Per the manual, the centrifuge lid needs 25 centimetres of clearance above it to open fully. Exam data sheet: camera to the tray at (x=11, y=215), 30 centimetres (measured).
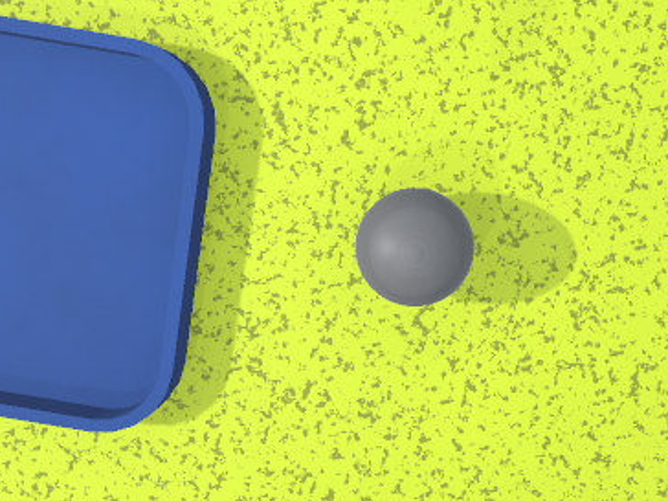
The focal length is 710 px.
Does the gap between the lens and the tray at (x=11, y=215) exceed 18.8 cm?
Yes.
